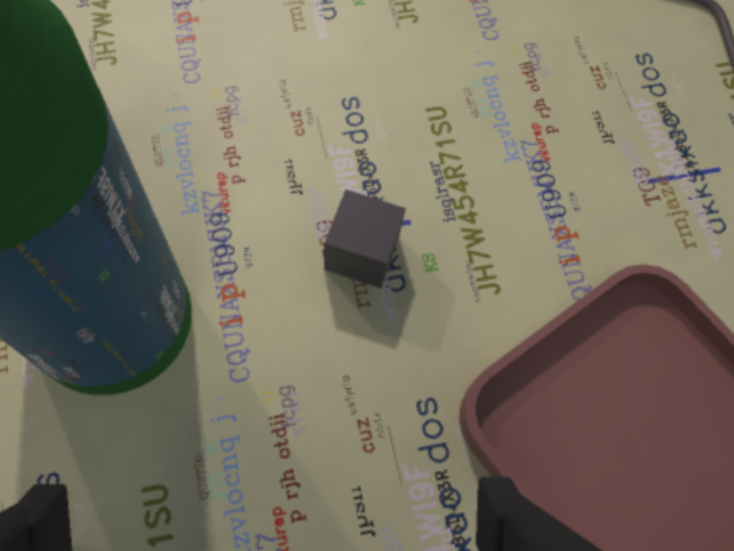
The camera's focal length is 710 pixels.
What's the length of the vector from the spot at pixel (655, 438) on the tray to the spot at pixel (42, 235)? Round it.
About 24 cm.
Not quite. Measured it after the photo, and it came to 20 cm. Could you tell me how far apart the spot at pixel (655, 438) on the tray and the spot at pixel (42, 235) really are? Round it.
20 cm.
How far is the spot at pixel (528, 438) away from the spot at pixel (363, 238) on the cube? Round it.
About 9 cm.
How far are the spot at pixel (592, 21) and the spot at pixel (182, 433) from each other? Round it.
About 24 cm.
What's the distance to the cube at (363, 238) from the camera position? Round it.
About 24 cm.
